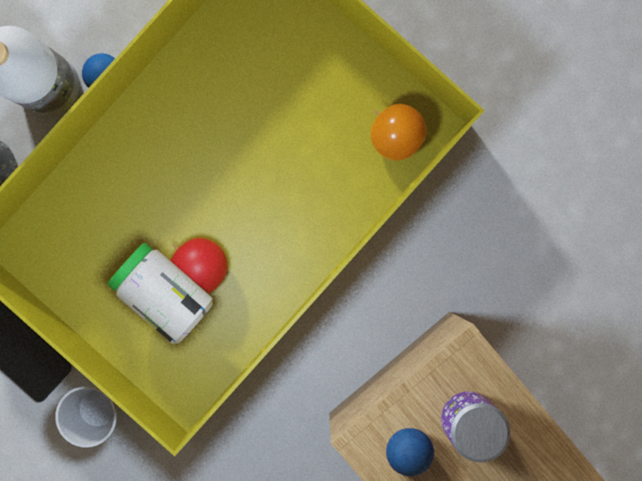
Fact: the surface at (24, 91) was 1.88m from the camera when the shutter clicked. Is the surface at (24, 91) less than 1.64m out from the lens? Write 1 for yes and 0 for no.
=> 0
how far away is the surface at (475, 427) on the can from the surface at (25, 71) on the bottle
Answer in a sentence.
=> As the crow flies, the surface at (25, 71) on the bottle to the surface at (475, 427) on the can is 0.82m.
